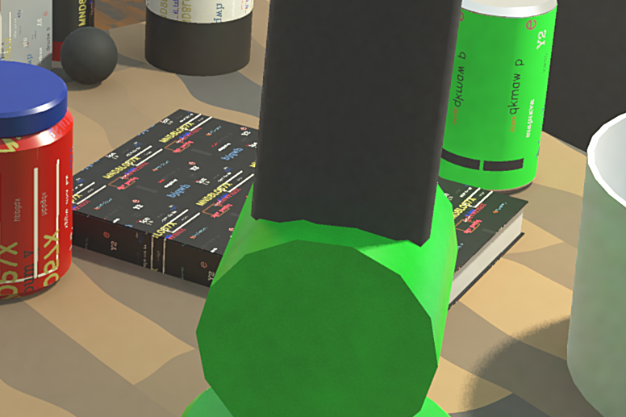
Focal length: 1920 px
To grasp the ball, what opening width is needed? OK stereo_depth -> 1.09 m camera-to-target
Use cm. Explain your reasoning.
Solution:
Distance ≈ 109.0 cm, as given
Endpoints: (60, 55), (117, 55)
Span in the image = 117 - 60 = 57 px
True span = distance · span in the image / focal length = 109.0 · 57 / 1920 = 3.2 cm
